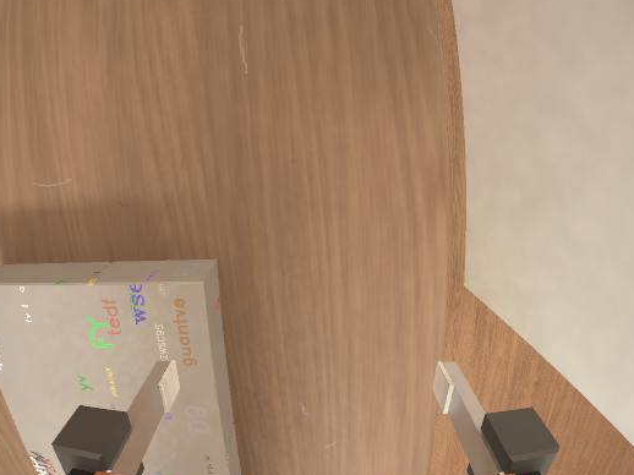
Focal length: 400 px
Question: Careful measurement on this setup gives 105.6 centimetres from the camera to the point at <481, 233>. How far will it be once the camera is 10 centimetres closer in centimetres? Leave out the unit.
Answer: 95.6

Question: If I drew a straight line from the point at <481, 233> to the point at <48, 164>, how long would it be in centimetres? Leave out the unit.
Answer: 106.2

